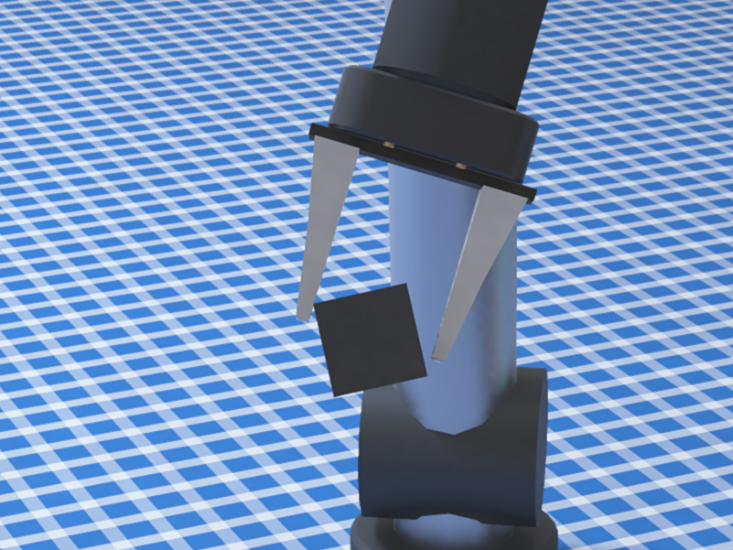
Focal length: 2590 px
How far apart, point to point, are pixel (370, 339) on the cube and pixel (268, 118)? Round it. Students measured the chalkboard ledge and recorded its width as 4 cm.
143 cm

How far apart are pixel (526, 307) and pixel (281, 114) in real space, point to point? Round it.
57 cm

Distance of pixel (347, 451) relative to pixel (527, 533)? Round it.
23 cm

